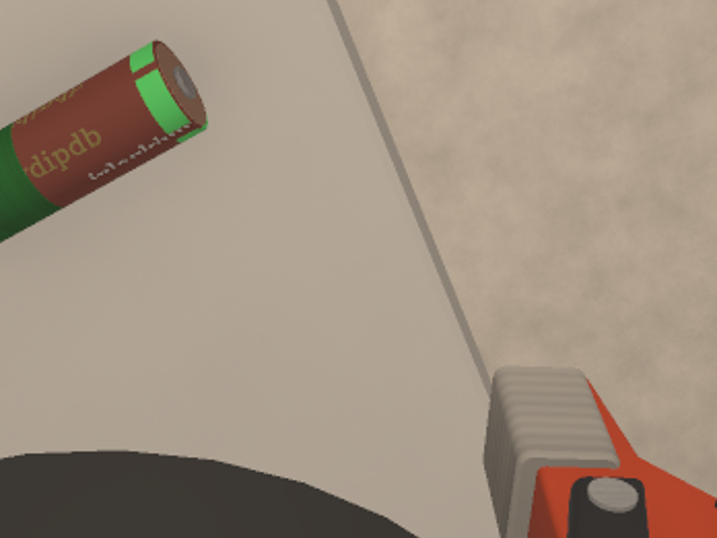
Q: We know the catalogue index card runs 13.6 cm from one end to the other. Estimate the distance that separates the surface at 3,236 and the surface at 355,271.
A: 7.9 cm
